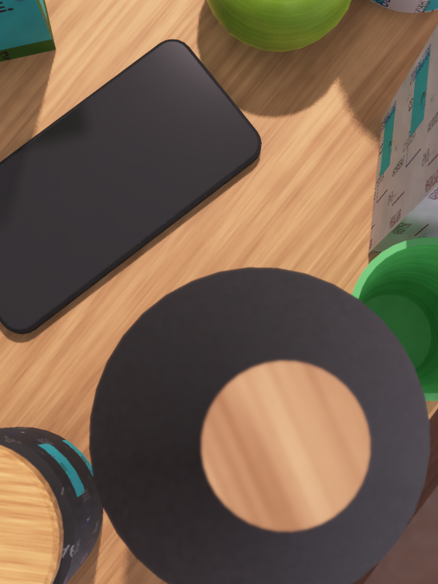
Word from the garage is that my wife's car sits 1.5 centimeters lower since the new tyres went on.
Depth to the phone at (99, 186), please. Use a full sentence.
The depth at the phone at (99, 186) is 48.7 centimeters.
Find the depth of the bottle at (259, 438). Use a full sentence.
The distance between the lens and the bottle at (259, 438) is 17.3 centimeters.
